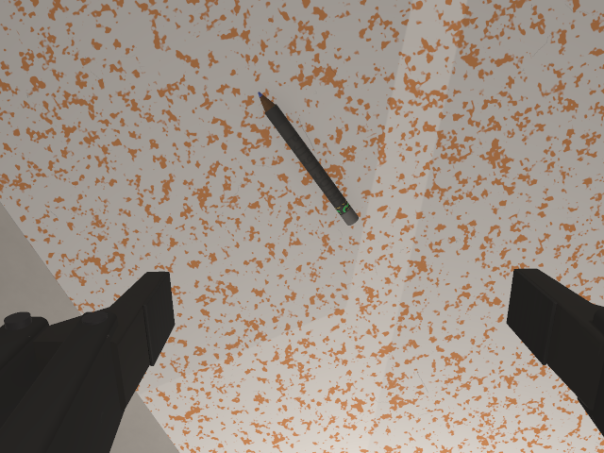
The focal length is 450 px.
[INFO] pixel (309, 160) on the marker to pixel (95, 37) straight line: 19.8 cm
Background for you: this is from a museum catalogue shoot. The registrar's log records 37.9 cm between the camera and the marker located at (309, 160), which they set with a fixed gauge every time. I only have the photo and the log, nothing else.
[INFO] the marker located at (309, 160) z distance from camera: 37.9 cm
